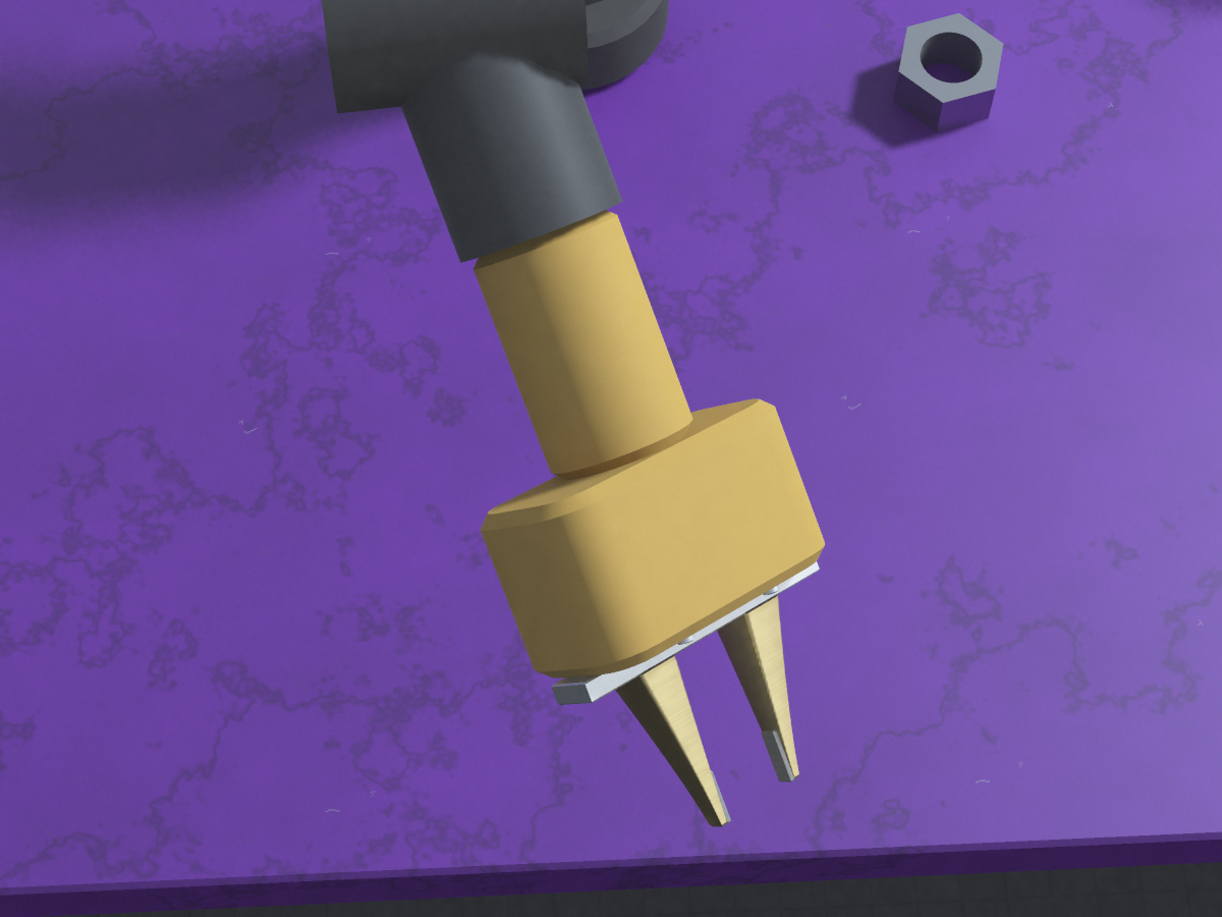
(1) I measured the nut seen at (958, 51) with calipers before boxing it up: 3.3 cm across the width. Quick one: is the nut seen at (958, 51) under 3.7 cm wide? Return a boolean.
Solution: true
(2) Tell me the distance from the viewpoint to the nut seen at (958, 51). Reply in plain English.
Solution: The camera is separated from the nut seen at (958, 51) by 86.1 cm.
